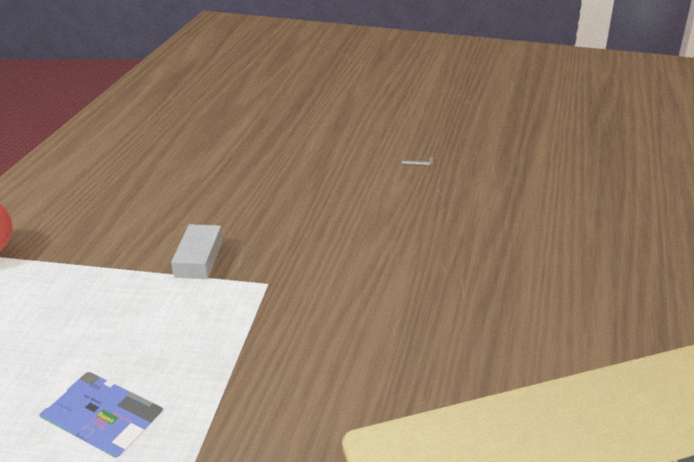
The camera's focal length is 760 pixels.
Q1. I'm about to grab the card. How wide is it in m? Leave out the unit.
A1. 0.053

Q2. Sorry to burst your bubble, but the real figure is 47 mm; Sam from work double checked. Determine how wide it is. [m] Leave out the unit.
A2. 0.047

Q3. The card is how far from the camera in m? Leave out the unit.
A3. 0.545

